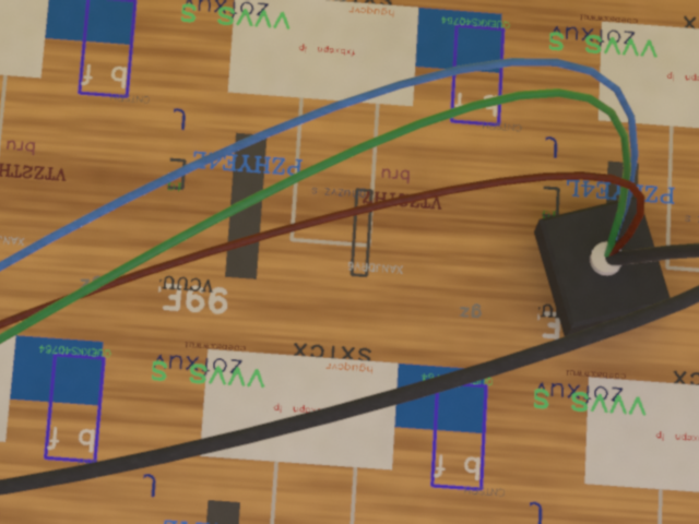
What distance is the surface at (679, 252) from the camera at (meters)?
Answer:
1.351
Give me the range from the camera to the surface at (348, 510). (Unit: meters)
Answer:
1.392
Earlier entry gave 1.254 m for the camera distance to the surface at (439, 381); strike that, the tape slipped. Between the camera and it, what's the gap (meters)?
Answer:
1.195
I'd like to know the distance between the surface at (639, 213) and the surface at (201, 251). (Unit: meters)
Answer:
0.227
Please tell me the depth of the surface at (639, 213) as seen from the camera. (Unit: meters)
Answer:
1.354
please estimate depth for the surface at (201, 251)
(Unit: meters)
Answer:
1.26
